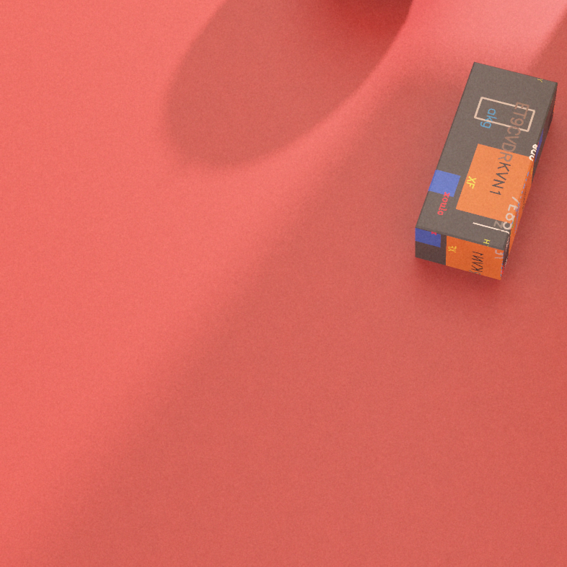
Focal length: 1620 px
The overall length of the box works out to 10.1 centimetres.
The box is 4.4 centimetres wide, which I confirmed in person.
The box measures 4.4 centimetres across.
